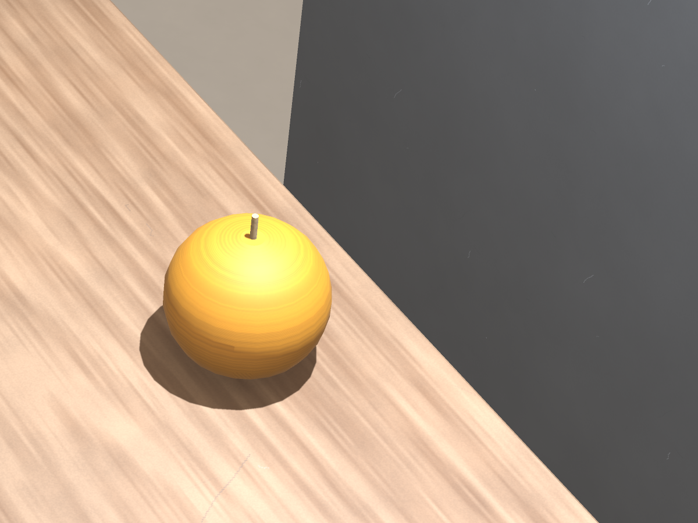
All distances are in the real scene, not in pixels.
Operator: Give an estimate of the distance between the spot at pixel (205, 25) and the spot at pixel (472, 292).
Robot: I'd say 133.1 centimeters.
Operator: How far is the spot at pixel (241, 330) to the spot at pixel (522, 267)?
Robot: 29 centimeters or so.
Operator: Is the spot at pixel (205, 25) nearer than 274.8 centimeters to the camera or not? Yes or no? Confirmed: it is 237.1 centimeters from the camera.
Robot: yes
